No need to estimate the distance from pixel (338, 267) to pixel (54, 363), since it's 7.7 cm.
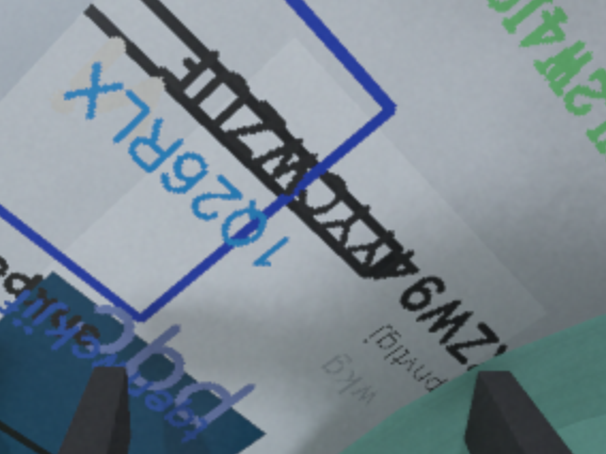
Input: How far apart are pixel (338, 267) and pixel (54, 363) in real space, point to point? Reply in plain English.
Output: The distance from pixel (338, 267) to pixel (54, 363) is 7.7 cm.
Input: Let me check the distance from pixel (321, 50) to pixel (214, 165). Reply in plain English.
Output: The Euclidean distance from pixel (321, 50) to pixel (214, 165) measures 3.4 cm.
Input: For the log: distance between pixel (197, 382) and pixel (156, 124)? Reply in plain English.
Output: From pixel (197, 382) to pixel (156, 124) it is 7.3 cm.
